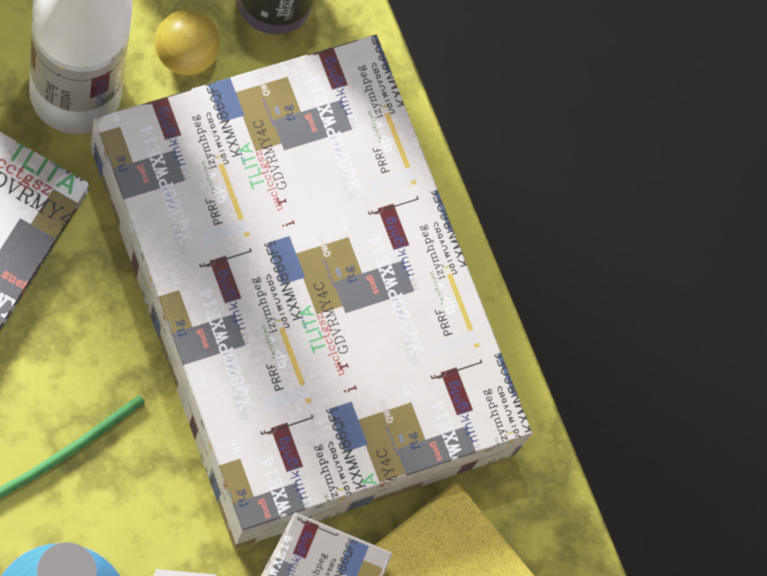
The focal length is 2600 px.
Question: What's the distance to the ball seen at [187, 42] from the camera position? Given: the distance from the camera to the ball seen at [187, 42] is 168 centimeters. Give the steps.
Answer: Depth ≈ 168.0 cm (given)
There's nothing to calculate: the depth is 168.0 cm.
